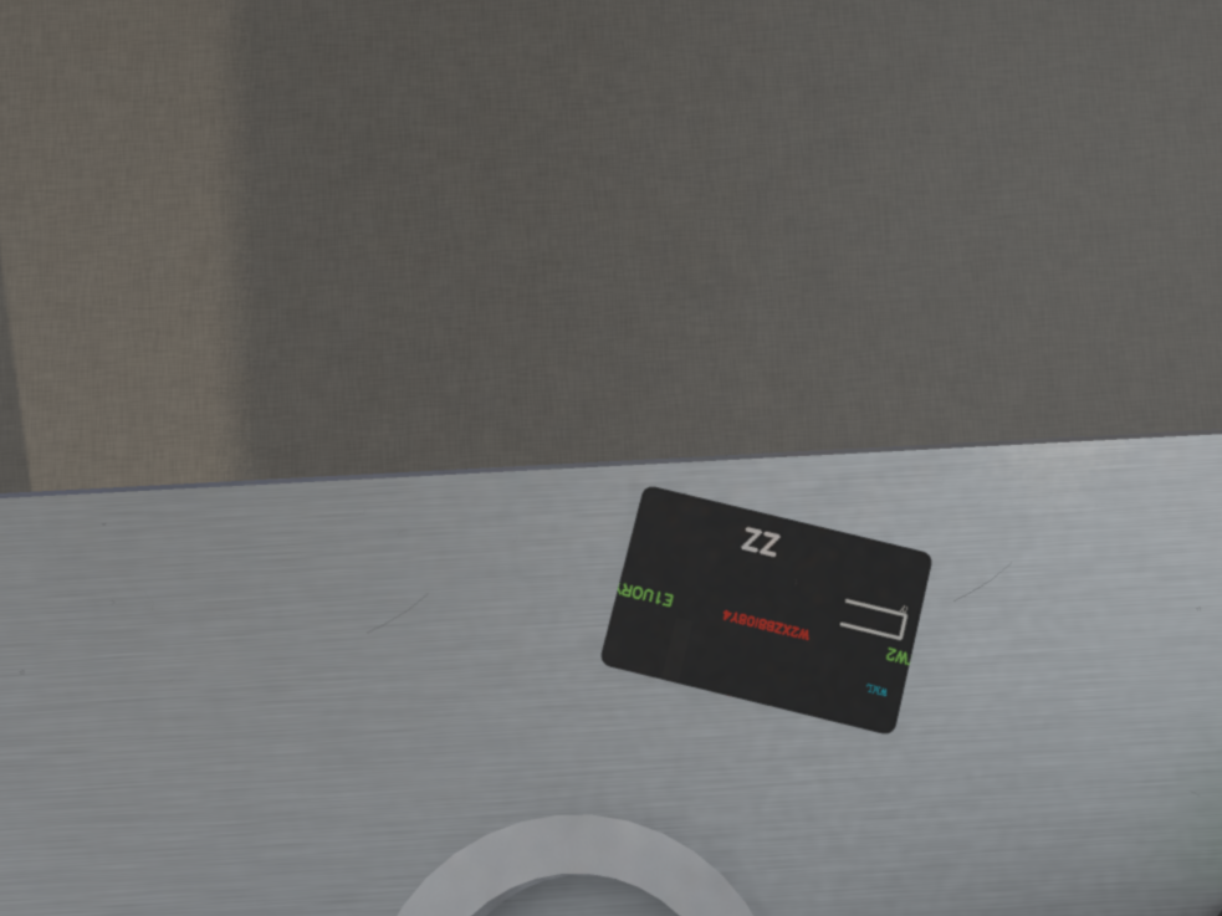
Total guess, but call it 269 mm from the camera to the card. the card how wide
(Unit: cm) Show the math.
Depth: about 51.9 cm
Edges: (746, 700), (789, 519)
Size in pixels = sqrt((789 - 746)^2 + (700 - 519)^2) = 186 px
Focal length: about 1810 px
Real size = depth * size in pixels / focal length = 51.9 * 186 / 1810 = 5.3 cm
